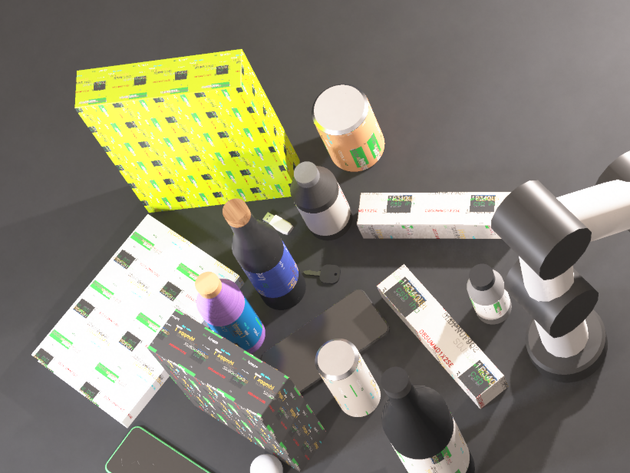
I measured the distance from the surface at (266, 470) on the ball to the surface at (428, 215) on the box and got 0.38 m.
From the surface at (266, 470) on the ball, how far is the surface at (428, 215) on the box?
0.38 m
